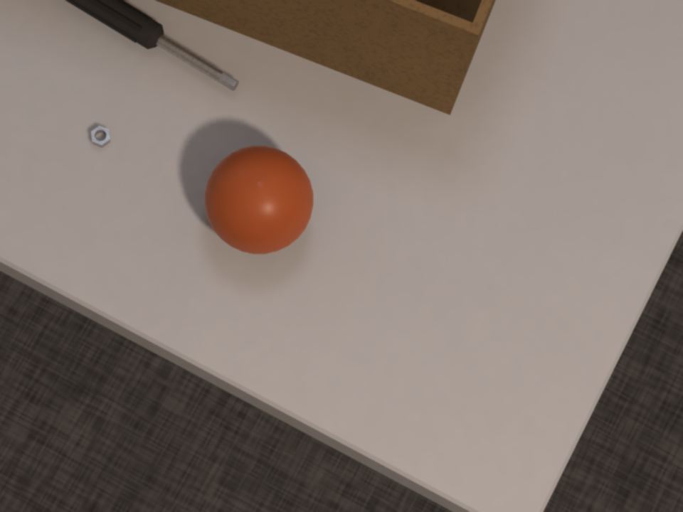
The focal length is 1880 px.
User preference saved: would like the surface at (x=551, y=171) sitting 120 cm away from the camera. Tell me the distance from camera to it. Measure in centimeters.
102.6 cm
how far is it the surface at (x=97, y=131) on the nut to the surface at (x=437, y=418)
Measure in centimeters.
23.8 cm
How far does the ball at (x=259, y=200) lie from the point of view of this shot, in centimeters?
95.4 cm
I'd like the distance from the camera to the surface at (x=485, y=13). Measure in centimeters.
91.8 cm
